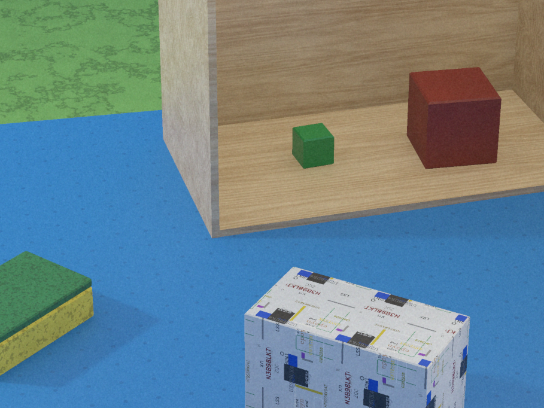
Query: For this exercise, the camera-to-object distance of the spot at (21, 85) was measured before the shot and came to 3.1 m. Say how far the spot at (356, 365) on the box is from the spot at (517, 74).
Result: approx. 0.475 m
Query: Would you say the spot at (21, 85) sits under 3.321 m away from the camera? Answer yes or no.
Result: yes
